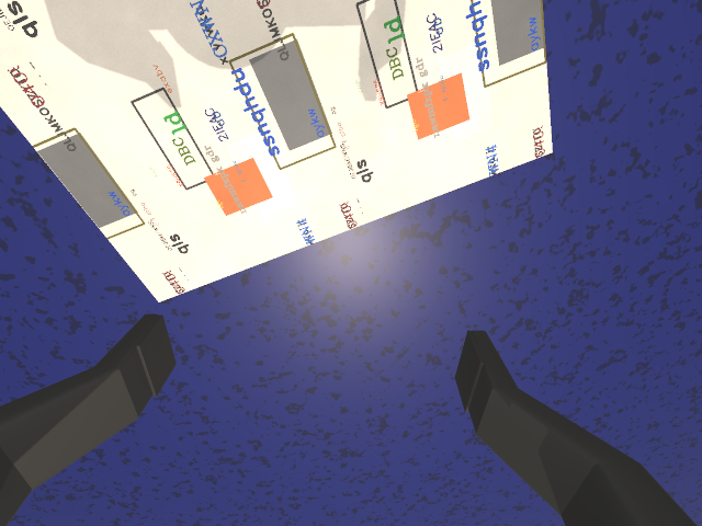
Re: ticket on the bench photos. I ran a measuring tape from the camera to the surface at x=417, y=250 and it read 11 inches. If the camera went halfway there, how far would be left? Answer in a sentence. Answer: That comes to 5.5 inches.
